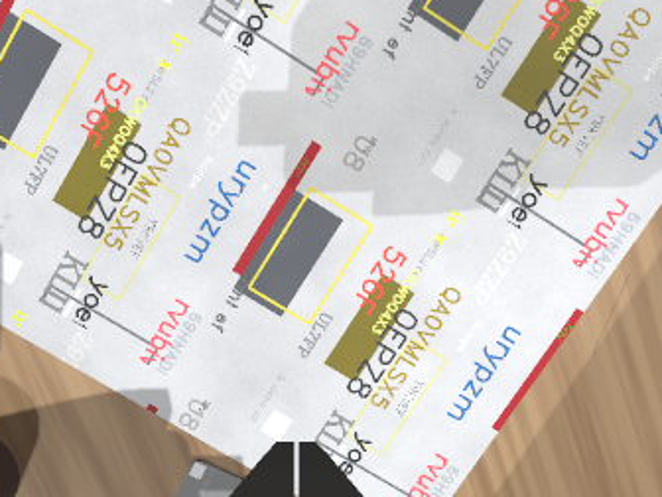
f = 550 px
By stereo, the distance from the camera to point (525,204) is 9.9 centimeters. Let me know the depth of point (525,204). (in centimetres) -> 9.9 centimeters
